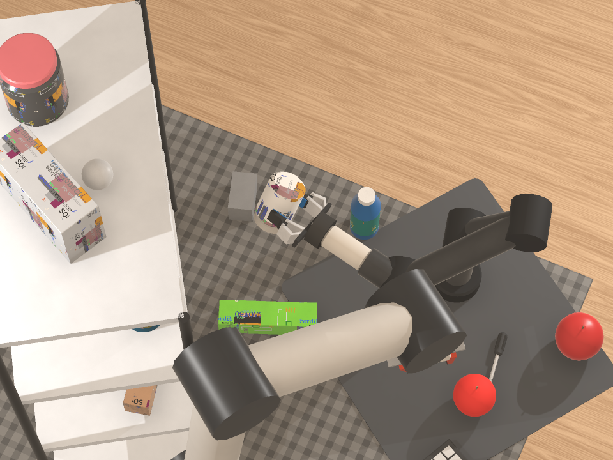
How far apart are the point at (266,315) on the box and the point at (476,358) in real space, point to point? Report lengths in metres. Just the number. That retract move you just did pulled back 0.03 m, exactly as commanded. 0.37
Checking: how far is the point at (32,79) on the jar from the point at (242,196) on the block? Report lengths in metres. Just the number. 0.83
